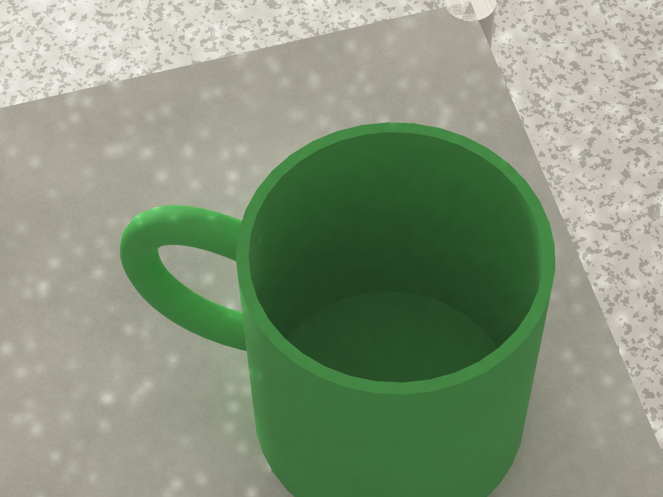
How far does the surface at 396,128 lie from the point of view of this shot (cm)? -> 40.6 cm
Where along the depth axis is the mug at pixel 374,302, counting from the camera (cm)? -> 46.9 cm
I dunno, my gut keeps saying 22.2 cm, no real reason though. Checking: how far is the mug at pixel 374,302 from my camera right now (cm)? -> 46.9 cm
